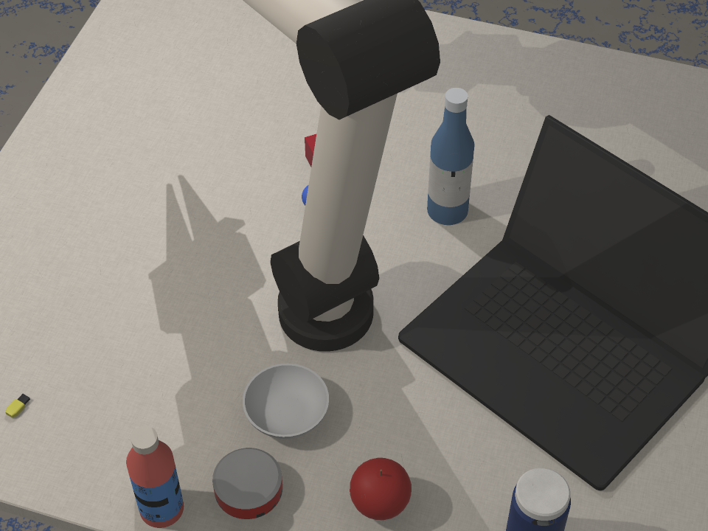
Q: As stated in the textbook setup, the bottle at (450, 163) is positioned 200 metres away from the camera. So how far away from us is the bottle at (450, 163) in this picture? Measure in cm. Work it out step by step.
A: 200 metres can't be right, so I'll go by the picture.
True span ≈ 5.9 cm
Edge pixels: (430, 154), (472, 157)
Span in the image = sqrt((472 - 430)^2 + (157 - 154)^2) = 42 px
Focal length ≈ 1330 px
Depth = focal length * true span / span in the image = 1330 * 5.9 / 42 = 186.8 cm
